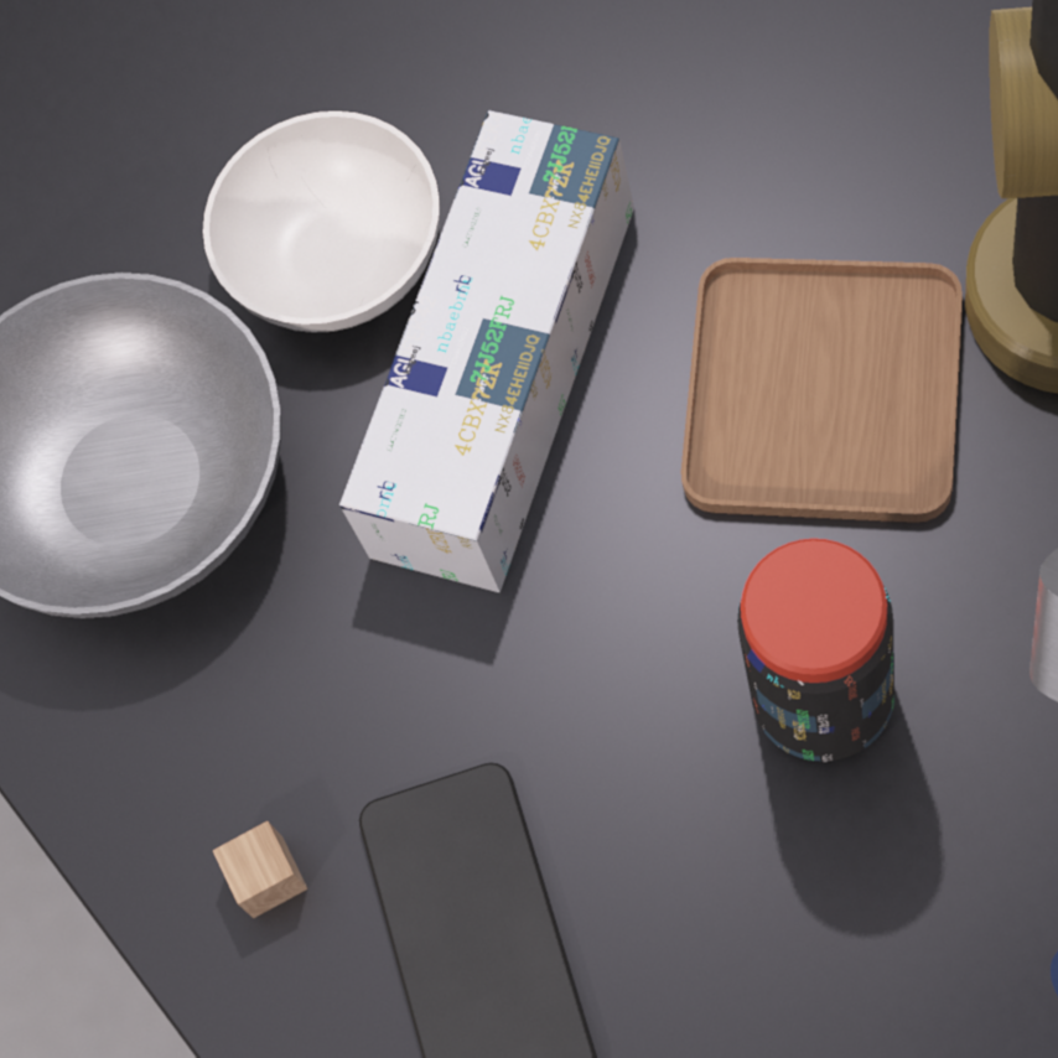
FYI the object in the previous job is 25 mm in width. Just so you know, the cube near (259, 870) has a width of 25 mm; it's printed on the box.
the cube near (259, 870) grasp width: 25 mm
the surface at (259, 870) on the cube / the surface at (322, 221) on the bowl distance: 283 mm
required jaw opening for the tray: 103 mm
